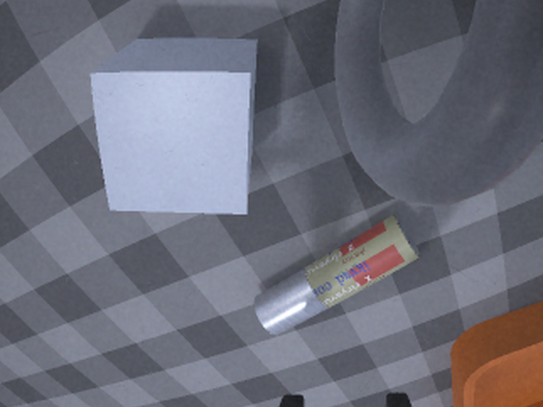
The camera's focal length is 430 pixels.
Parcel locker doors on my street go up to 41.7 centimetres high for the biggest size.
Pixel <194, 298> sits 17.7 centimetres from the camera.
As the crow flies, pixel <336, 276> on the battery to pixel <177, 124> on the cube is 8.2 centimetres.
